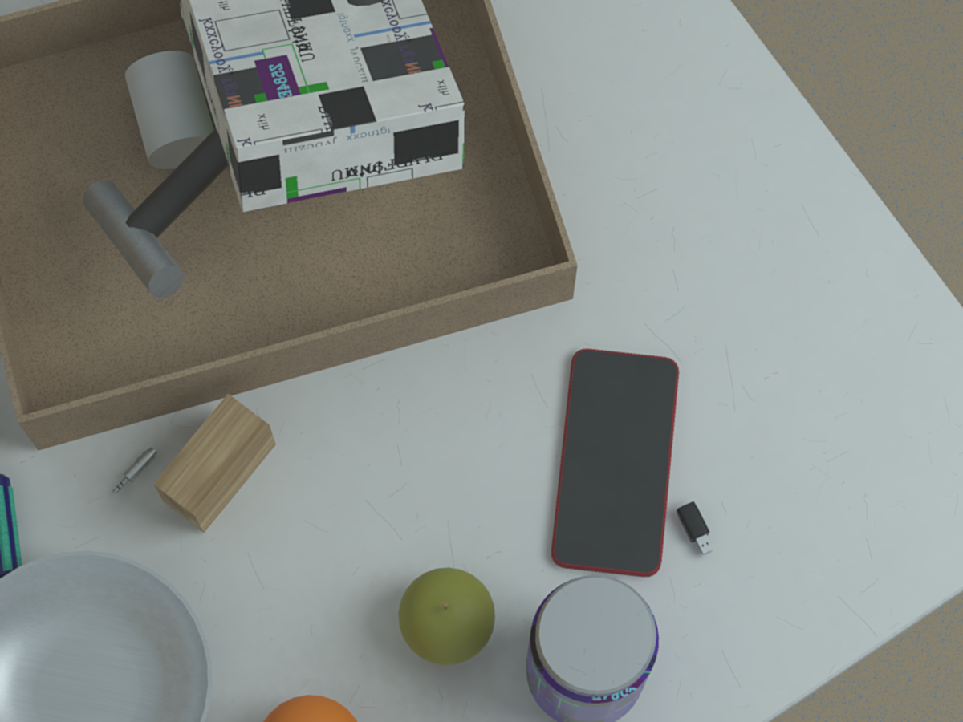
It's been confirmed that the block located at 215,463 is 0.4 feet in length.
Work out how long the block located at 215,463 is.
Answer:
0.4 feet
